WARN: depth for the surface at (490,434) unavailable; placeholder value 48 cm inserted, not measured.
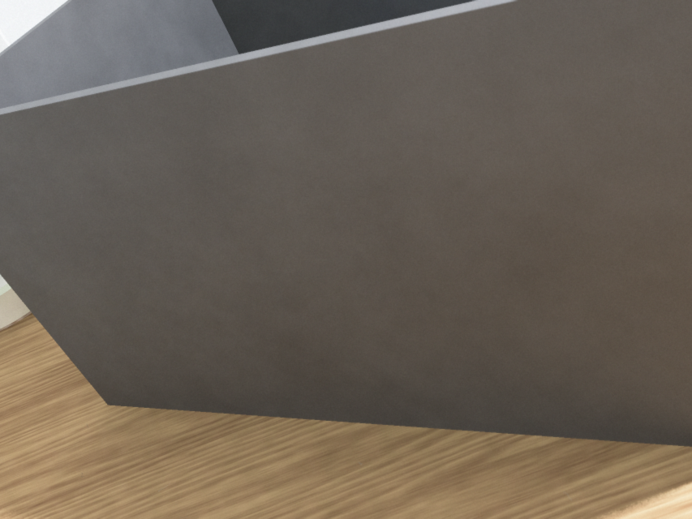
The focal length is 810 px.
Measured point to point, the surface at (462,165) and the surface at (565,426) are 15 cm apart.
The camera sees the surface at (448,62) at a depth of 27 cm.
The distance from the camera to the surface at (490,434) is 41 cm.
